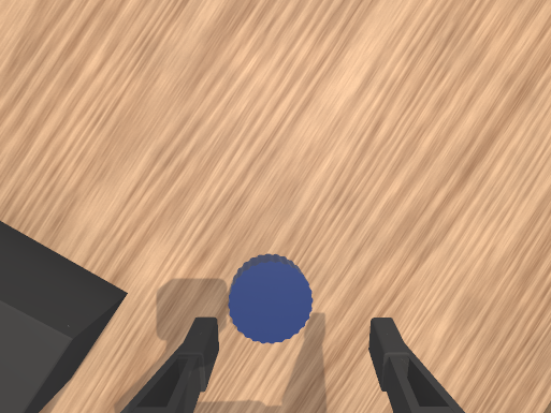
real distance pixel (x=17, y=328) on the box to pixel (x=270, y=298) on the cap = 135 mm
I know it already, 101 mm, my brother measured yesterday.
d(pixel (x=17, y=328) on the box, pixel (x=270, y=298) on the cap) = 101 mm
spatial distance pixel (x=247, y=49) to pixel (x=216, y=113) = 38 mm
